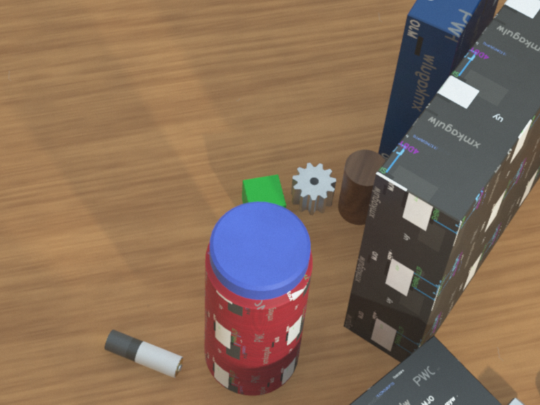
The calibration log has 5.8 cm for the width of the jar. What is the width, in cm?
5.8 cm
